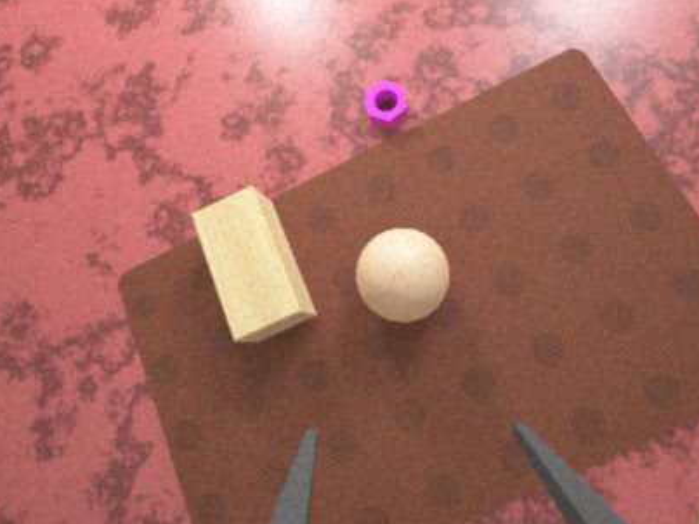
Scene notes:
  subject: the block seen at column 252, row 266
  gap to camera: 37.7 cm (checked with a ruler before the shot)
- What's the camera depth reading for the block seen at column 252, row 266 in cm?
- 37.7 cm
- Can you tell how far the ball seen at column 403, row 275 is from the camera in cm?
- around 33.9 cm
